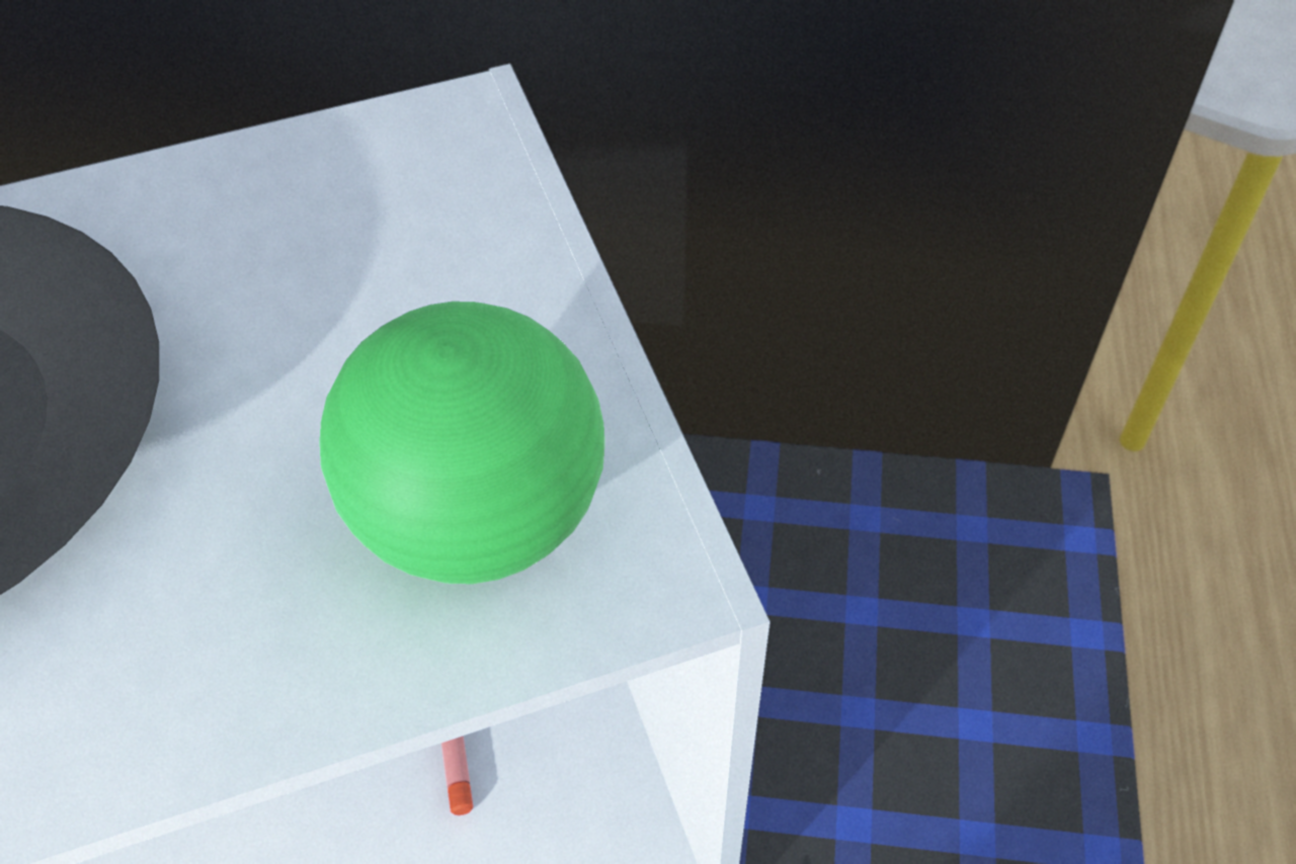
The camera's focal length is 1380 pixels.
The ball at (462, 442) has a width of 0.064 m.
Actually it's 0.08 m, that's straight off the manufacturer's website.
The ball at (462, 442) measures 0.08 m across.
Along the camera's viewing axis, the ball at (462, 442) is 0.366 m out.
